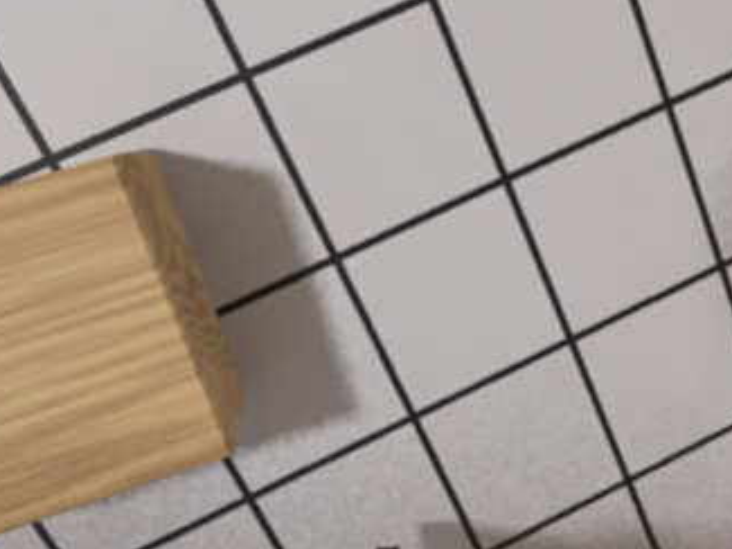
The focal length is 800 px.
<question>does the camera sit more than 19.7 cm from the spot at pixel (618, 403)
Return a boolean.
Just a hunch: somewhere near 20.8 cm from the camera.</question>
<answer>False</answer>
